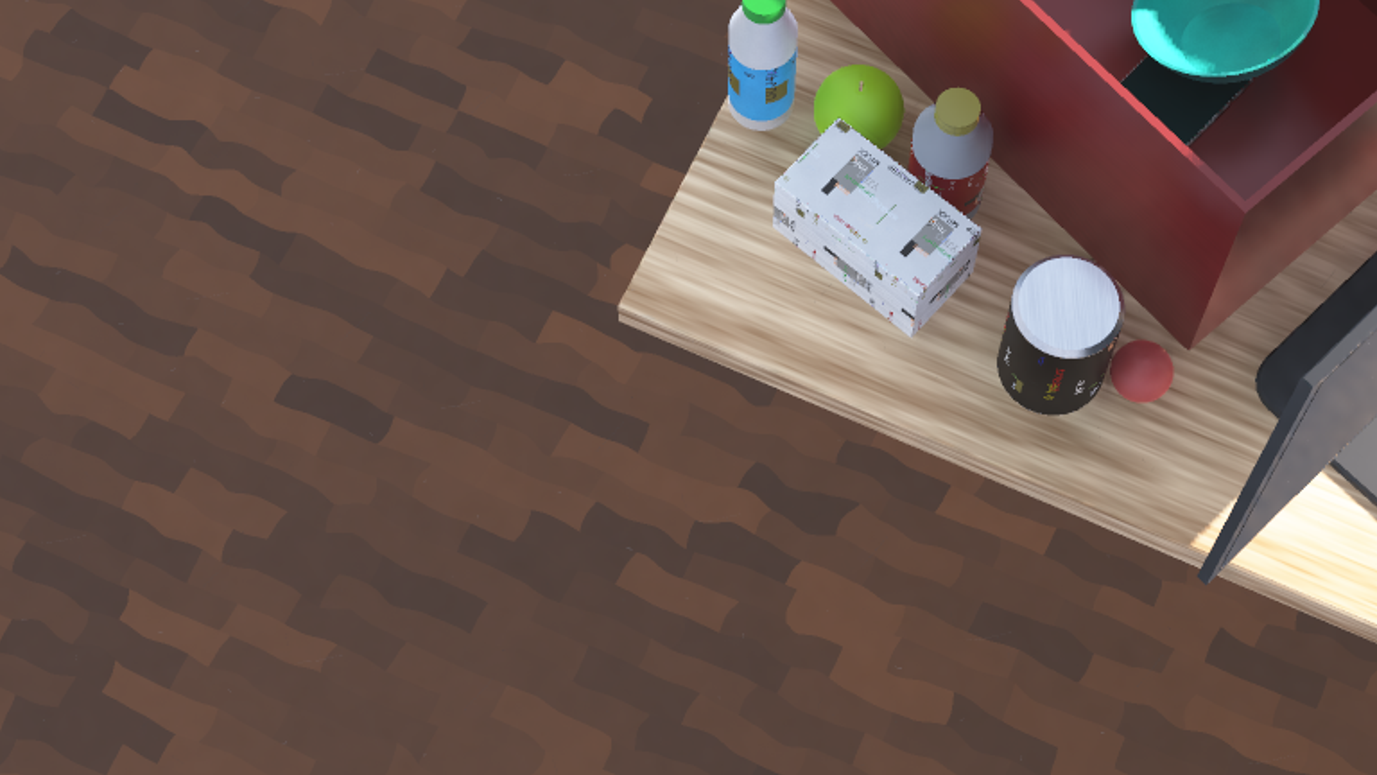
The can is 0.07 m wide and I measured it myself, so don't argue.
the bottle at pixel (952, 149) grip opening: 0.05 m
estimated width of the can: 0.07 m
